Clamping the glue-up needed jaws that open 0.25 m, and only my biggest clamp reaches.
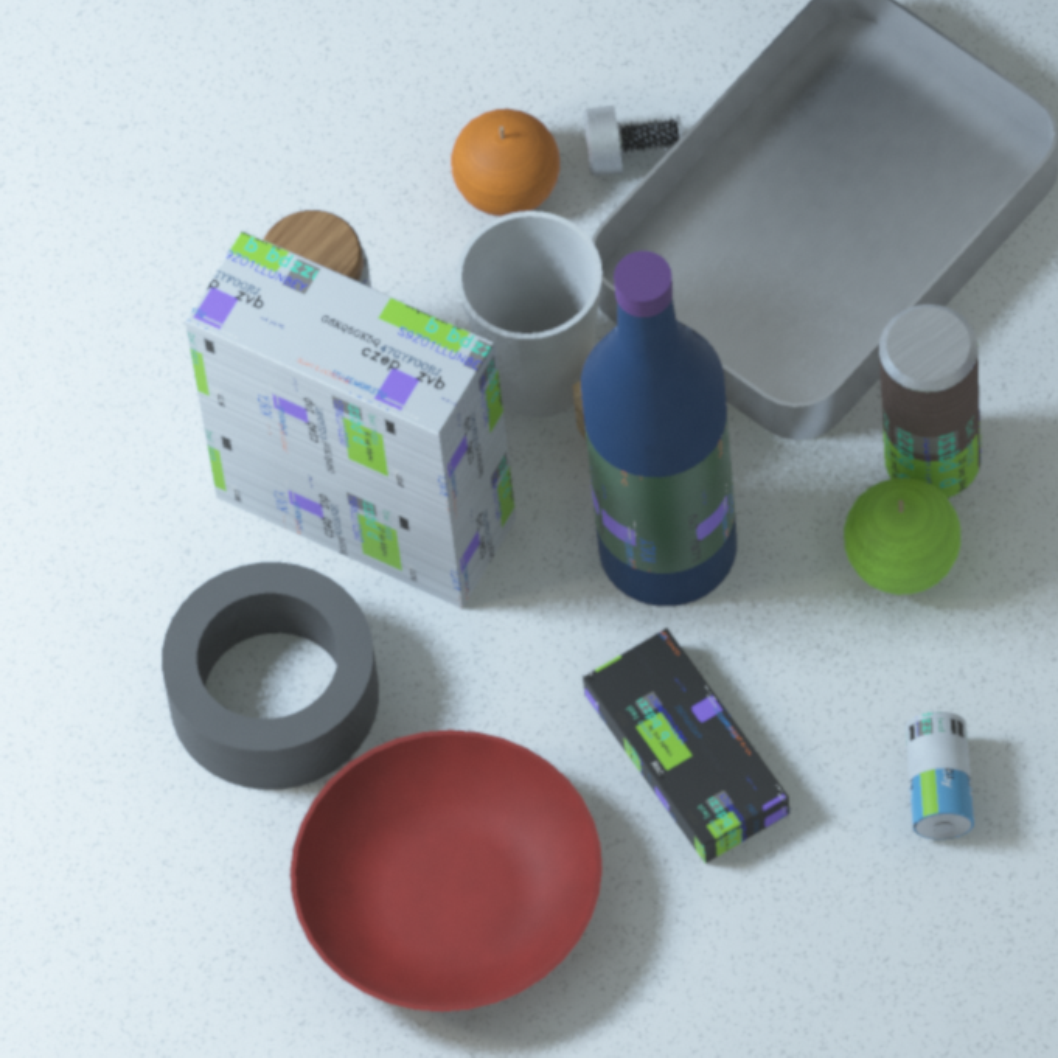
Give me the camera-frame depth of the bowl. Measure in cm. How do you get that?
True size ≈ 16.6 cm
Opposite edges: (289, 870), (602, 870)
Size in pixels = 602 - 289 = 313 px
Focal length ≈ 9790 px
Distance = focal length * true size / size in pixels = 9790 * 16.6 / 313 = 519.2 cm
